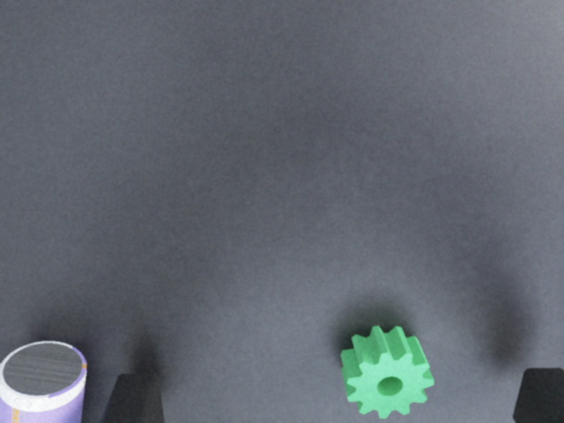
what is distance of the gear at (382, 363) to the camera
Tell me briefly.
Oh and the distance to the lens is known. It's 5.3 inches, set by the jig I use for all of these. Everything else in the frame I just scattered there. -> The distance between the lens and the gear at (382, 363) is 5.3 inches.
